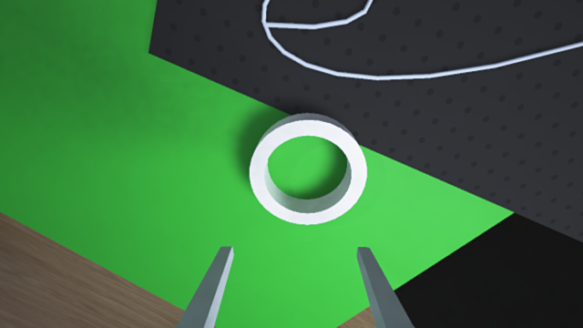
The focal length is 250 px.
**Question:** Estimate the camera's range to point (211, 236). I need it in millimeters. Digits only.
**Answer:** 281

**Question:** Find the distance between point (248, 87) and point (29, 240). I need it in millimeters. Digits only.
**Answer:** 1779

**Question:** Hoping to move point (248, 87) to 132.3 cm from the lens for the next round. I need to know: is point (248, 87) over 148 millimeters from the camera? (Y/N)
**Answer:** Y

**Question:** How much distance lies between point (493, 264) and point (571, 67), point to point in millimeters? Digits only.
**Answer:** 508

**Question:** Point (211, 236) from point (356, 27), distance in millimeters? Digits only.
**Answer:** 249

